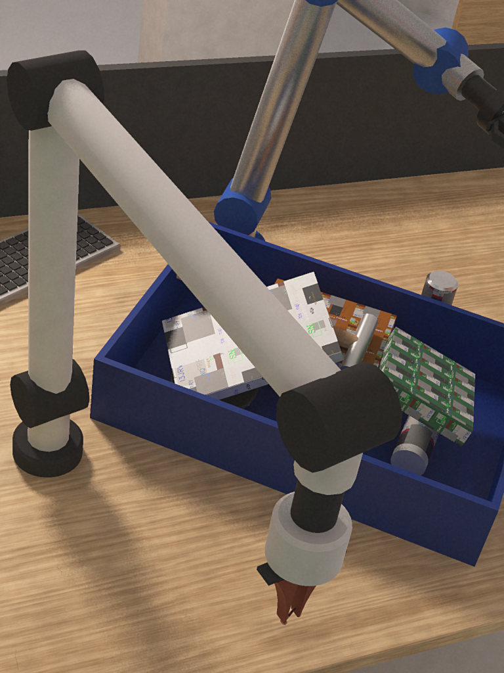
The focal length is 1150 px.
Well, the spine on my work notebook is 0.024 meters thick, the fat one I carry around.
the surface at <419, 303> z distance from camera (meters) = 1.87
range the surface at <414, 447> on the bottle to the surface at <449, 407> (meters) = 0.11
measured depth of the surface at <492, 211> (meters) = 2.31
